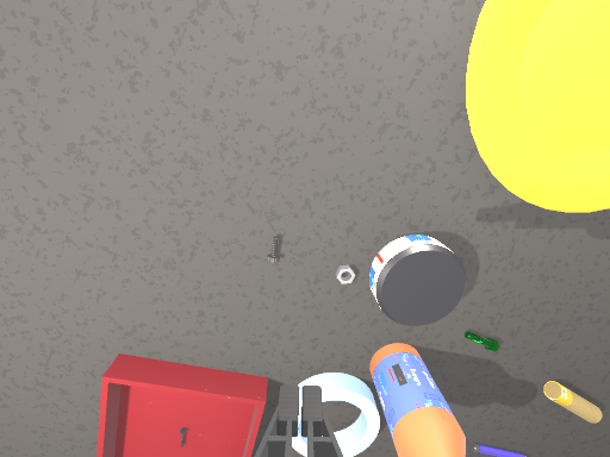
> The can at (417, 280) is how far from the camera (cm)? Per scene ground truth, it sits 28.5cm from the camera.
28.5 cm
